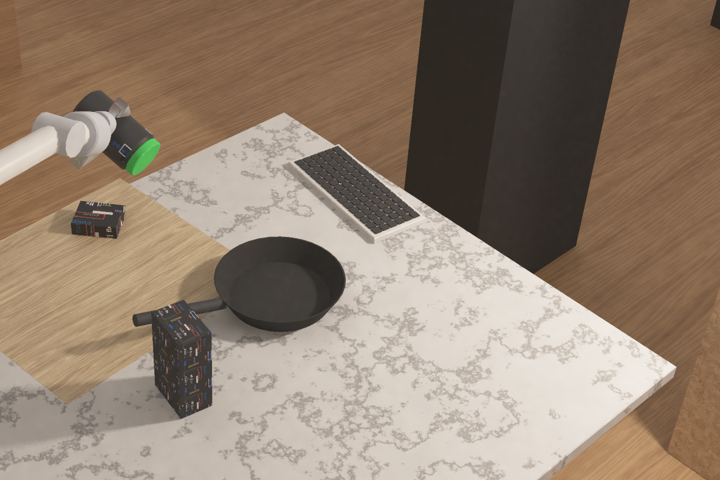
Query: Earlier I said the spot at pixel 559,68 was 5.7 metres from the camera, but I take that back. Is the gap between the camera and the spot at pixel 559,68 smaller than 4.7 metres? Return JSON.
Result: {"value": true}
